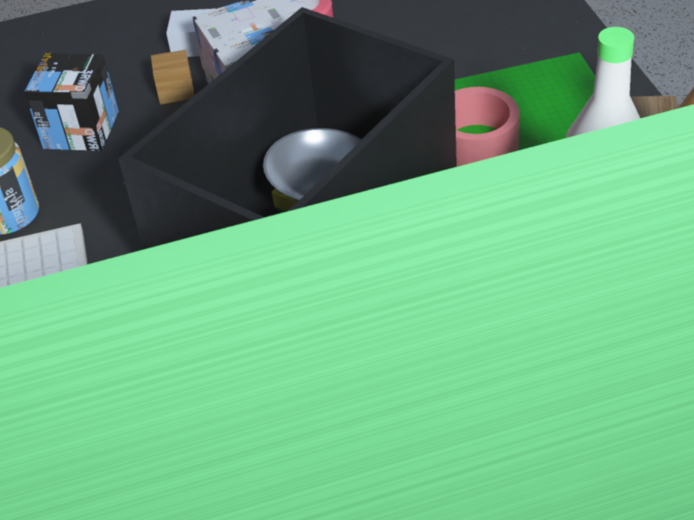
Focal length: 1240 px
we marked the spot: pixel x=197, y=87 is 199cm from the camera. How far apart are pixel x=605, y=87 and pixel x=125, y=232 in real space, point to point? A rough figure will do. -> 73cm
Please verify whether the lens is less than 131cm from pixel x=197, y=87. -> no
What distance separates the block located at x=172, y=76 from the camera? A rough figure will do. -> 193cm
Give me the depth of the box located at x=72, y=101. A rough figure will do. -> 183cm
